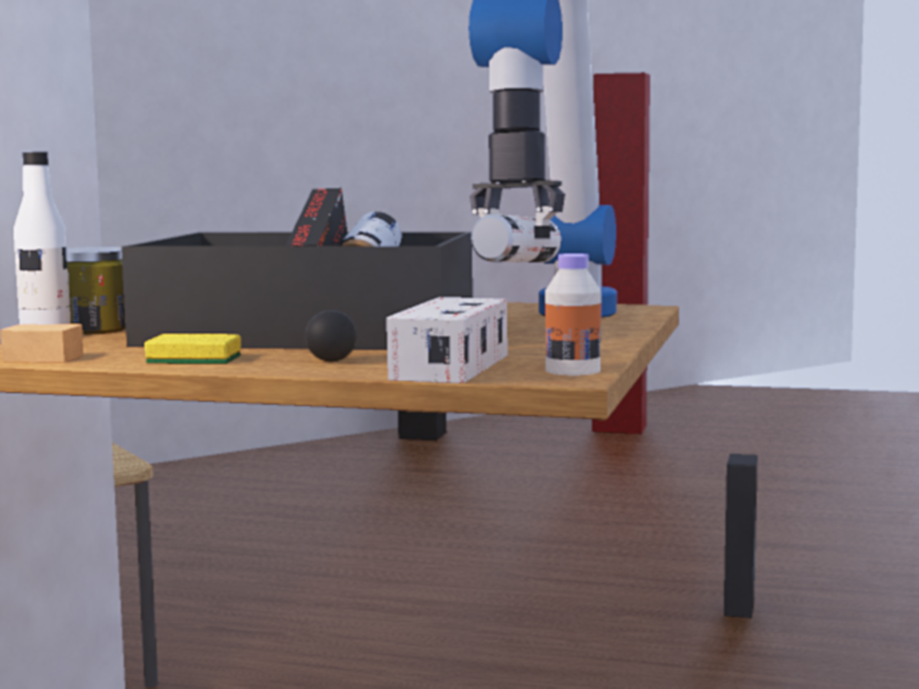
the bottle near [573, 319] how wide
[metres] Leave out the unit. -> 0.05
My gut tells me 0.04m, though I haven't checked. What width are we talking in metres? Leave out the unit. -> 0.05
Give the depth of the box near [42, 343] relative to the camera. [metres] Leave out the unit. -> 1.42
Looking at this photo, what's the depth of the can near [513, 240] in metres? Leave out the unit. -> 1.43
